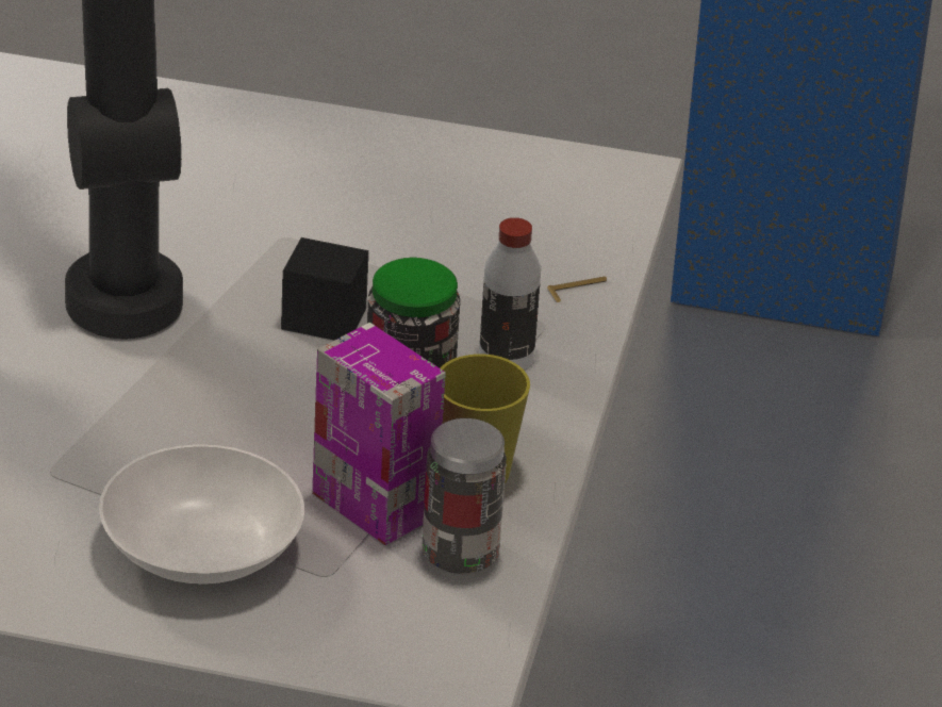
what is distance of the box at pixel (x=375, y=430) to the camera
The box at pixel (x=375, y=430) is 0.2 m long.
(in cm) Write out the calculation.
True size ≈ 20.0 cm (as stated)
Edge pixels: (374, 537), (382, 331)
Size in the image = √((382 − 374)² + (537 − 331)²) = 206 px
Focal length ≈ 3810 px
Distance from the camera = focal length × true size / size in the image = 3810 × 20.0 / 206 = 369.9 cm
